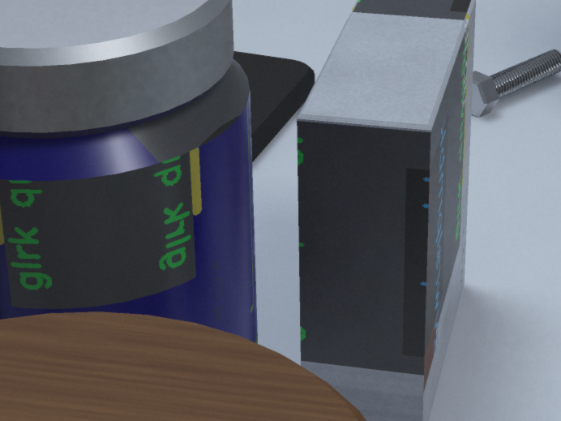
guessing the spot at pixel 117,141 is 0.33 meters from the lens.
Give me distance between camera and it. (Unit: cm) around 25.3 cm
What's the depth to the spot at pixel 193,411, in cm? around 18.7 cm
